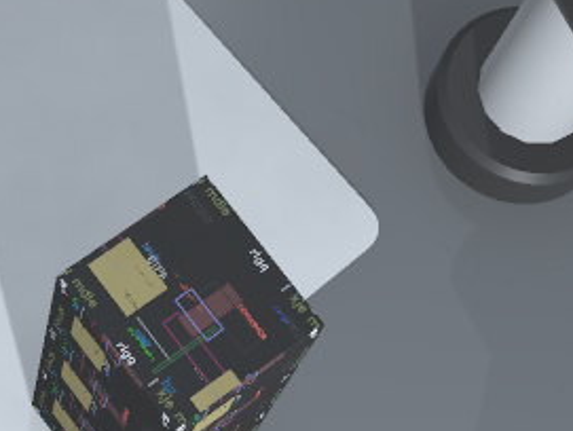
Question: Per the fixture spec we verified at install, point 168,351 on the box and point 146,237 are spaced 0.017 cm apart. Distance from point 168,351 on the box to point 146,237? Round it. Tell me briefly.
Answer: 0.017 cm can't be right. It looks like about 4 cm.

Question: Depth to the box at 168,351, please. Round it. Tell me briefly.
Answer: Looks like 73 cm.

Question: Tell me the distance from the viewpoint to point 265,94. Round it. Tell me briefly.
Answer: 98 cm, roughly.

